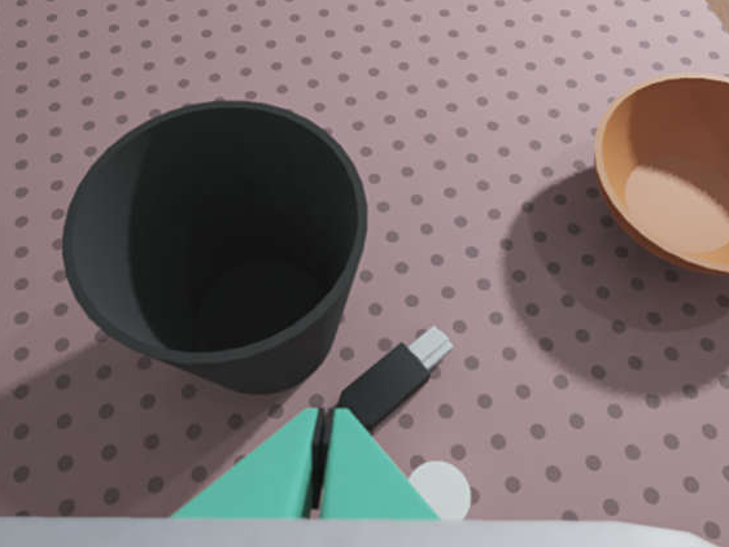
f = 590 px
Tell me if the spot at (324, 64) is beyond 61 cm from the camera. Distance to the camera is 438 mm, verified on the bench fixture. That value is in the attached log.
no
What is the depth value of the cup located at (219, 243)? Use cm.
33.6 cm
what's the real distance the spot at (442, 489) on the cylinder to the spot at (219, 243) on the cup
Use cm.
17.9 cm
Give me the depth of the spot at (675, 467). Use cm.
31.3 cm
